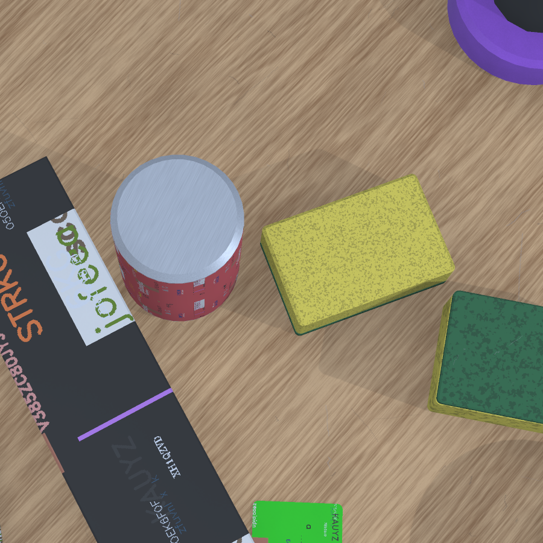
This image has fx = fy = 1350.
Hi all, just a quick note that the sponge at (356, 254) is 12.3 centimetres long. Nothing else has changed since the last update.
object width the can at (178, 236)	8.3 centimetres
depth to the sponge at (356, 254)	96 centimetres
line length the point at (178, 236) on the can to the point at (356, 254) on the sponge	15.4 centimetres
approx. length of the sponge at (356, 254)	12.3 centimetres
